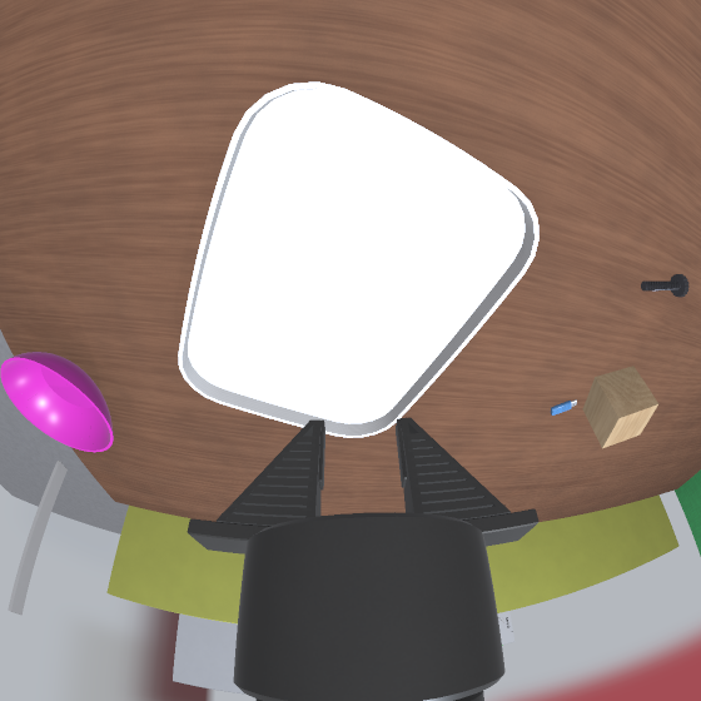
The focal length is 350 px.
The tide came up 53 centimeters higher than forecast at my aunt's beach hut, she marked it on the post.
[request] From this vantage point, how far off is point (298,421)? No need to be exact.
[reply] about 28 centimeters
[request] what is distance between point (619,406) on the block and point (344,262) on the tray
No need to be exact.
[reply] about 27 centimeters
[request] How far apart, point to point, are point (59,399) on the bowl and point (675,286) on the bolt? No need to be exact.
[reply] about 58 centimeters
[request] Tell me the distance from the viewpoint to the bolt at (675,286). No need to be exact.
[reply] about 19 centimeters
